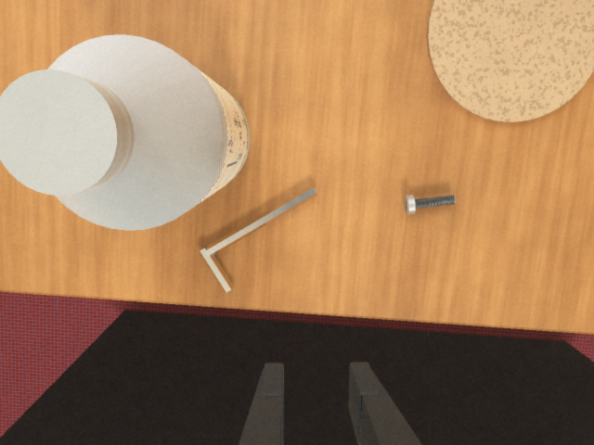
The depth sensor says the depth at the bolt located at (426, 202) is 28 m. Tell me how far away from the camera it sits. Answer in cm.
It looks closer to 28.3 centimeters, so I'd double-check that 28 m.
